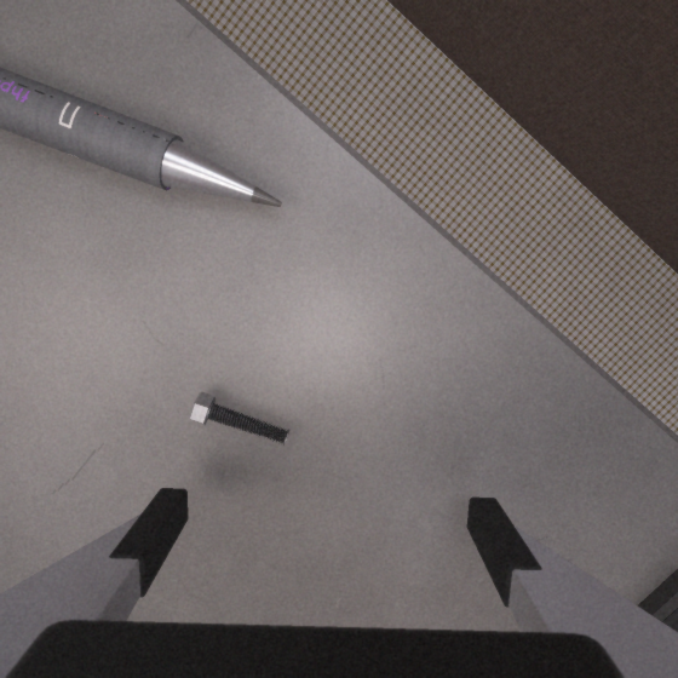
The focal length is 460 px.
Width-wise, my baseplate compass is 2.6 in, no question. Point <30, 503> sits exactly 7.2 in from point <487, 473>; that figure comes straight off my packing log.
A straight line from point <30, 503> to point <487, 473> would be 7.2 in long.
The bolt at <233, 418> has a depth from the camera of 6.7 in.
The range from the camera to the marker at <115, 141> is 5.6 in.
